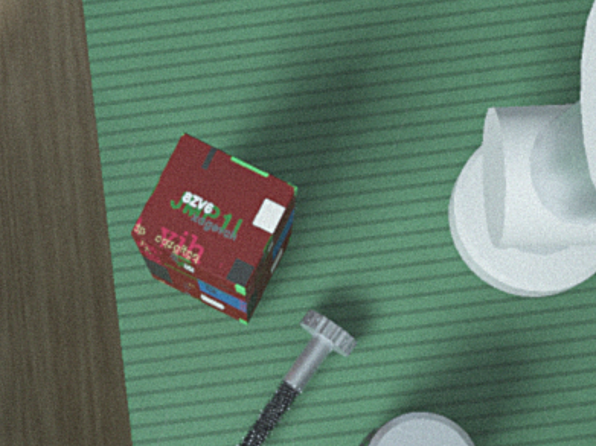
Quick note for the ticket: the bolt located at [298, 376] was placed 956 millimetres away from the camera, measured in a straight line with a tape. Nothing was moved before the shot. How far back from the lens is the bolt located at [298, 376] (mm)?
956 millimetres

